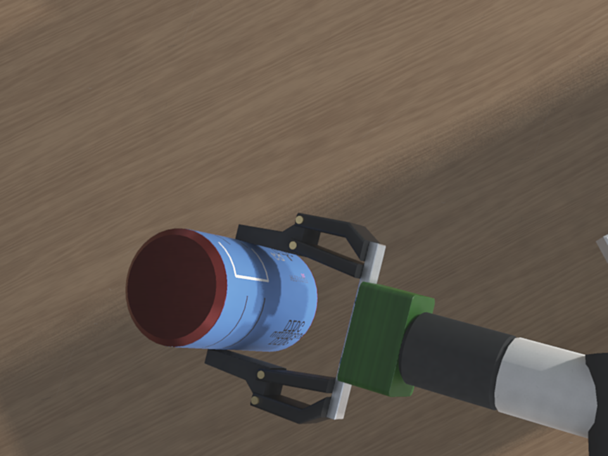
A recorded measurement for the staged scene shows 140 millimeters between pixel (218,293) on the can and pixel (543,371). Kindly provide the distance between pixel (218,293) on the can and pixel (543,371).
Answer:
140 millimeters
